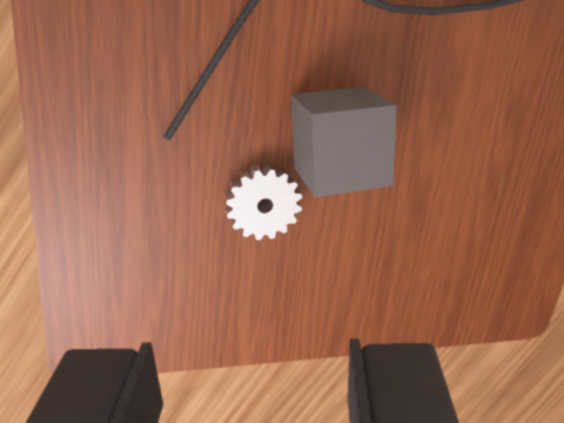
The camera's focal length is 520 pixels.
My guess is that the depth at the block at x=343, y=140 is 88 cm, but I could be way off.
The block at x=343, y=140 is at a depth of 26 cm.
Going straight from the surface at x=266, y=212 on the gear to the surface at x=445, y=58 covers 14 cm.
